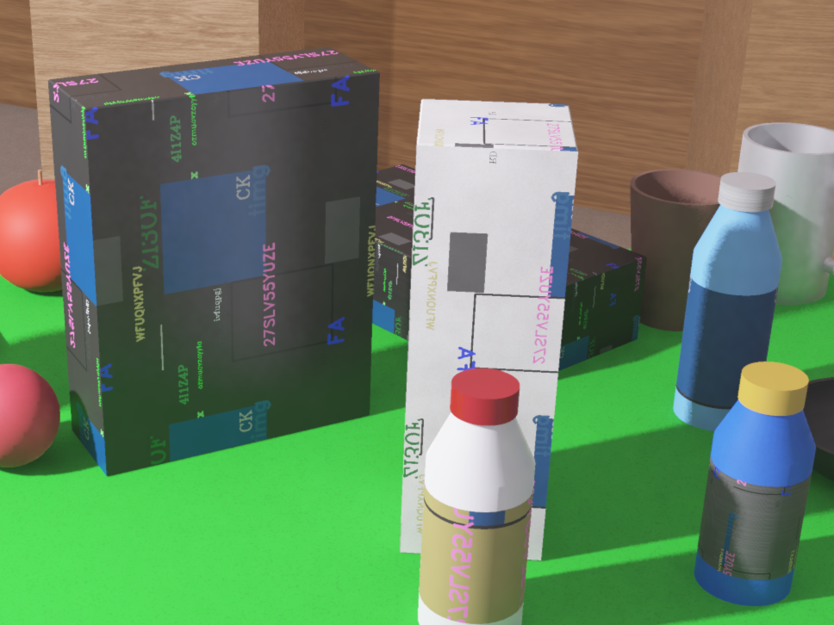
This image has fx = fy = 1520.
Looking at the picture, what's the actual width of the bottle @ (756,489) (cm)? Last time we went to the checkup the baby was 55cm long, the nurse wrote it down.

4.6cm

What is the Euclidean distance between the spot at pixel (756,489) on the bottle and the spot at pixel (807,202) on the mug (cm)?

38.2cm

